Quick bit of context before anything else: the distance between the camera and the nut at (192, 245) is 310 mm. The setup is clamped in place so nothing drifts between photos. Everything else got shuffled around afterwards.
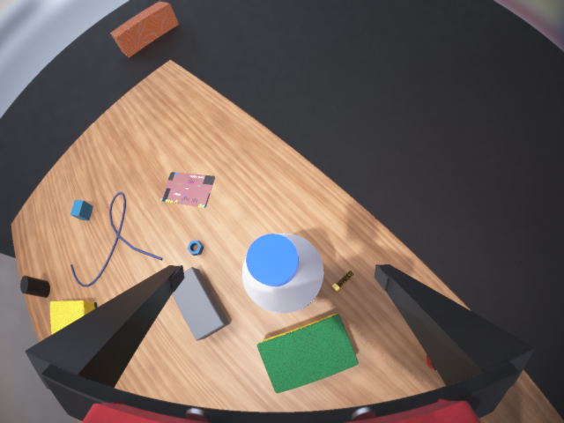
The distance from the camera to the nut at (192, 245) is 310 mm.
